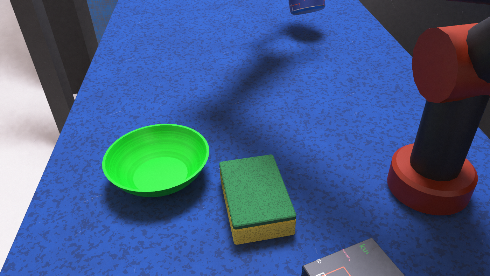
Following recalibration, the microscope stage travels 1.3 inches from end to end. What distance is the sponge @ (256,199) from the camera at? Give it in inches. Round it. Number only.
16

